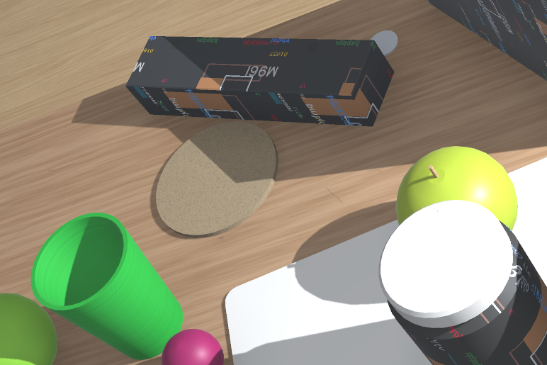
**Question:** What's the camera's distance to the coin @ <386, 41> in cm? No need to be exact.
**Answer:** About 102 cm.

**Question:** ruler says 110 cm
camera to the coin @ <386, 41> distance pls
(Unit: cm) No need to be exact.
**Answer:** 110 cm.

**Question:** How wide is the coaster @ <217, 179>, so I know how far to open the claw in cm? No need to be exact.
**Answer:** About 10 cm.

